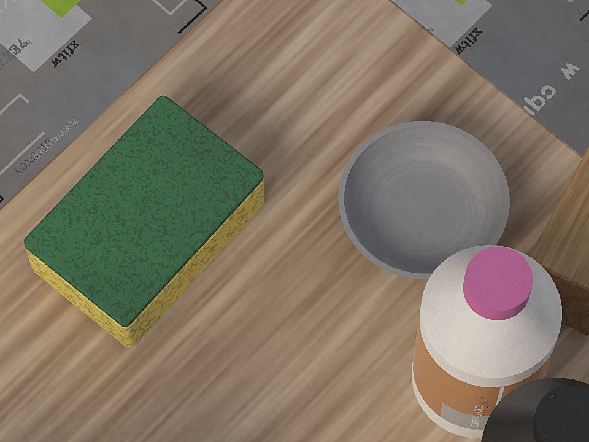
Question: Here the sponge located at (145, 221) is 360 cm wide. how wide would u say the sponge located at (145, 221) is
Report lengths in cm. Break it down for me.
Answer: 360 cm can't be right, so I'll go by the picture.
Distance ≈ 112.7 cm
Edges: (91, 169), (202, 271)
Apparent span = √((202 − 91)² + (271 − 169)²) = 151 px
Focal length ≈ 2260 px
Actual span = distance × apparent span ÷ focal length = 112.7 × 151 ÷ 2260 = 7.5 cm
